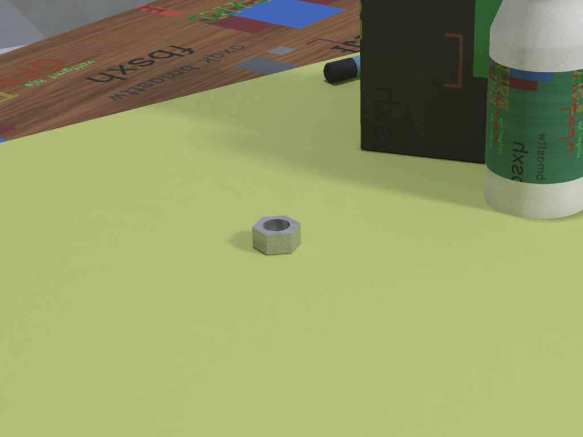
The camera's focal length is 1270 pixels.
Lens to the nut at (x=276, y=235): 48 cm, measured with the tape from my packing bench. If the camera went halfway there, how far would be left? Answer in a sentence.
It works out to 24 cm.
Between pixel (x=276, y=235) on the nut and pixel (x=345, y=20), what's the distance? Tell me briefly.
30.7 cm
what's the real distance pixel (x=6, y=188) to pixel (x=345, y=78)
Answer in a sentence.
I get 19.4 cm.
